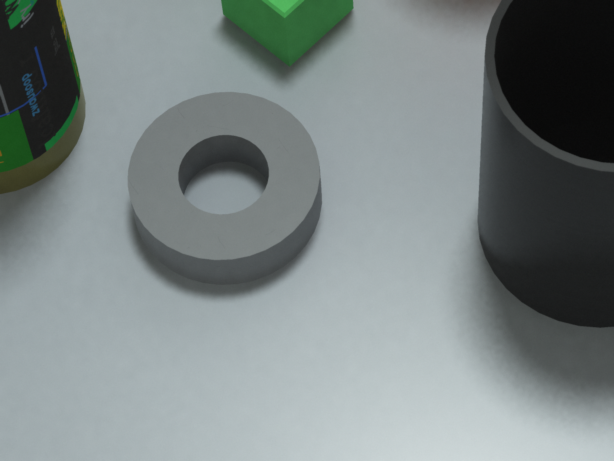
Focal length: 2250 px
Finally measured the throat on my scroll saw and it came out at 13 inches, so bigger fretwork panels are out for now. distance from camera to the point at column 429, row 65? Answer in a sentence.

It's about 32.6 inches away.

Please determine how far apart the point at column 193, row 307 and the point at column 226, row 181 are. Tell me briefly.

Roughly 2 inches in a straight line.

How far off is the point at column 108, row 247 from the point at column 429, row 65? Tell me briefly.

Approximately 5.4 inches.

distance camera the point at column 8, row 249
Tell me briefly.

31.5 inches or so.

